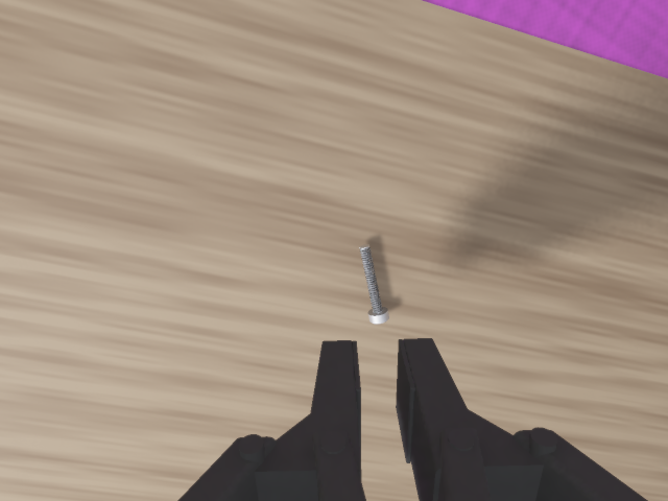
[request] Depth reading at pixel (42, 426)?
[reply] 0.164 m
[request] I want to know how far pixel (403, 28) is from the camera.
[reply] 0.138 m
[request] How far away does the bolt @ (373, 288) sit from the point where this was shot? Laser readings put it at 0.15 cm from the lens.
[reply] That 0.15 cm doesn't fit this picture. I'd estimate 0.155 m.
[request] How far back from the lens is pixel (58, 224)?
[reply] 0.144 m
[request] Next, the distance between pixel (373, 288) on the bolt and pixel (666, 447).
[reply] 0.165 m
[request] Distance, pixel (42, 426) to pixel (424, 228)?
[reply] 0.165 m
